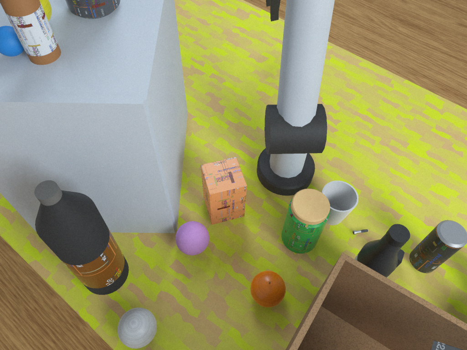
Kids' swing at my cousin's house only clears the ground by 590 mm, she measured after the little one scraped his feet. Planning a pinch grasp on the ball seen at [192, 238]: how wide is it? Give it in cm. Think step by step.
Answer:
Depth ≈ 76.7 cm
Opposite edges: (175, 238), (209, 238)
Span in the image = 209 − 175 = 34 px
Focal length ≈ 400 px
Actual span = depth × span in the image / focal length = 76.7 × 34 / 400 = 6.5 cm
